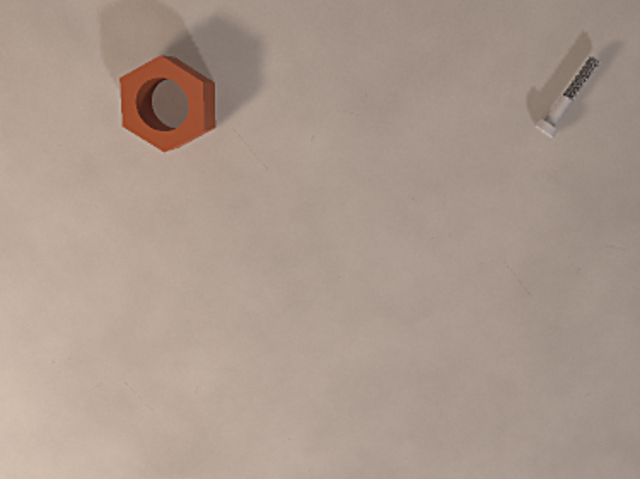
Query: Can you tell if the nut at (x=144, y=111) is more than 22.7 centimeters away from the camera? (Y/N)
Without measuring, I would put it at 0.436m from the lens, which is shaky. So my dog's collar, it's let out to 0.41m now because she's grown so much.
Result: Y.
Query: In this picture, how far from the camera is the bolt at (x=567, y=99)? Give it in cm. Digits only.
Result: 29.8
